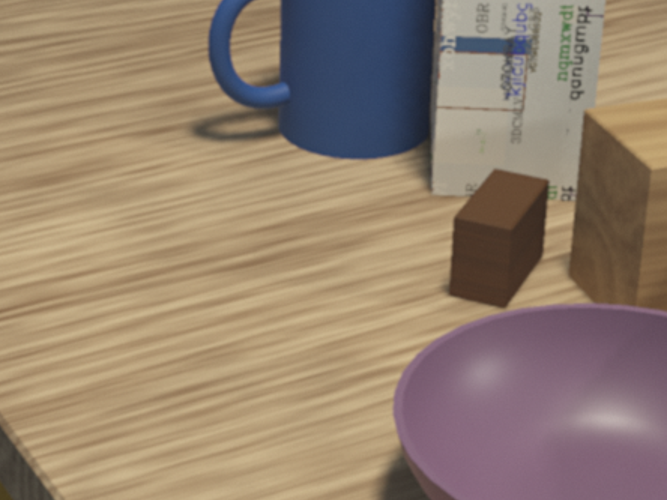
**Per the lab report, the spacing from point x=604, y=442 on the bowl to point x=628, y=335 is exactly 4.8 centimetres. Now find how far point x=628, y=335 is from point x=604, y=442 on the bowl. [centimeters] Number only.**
4.8

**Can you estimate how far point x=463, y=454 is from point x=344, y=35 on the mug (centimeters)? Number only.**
31.2

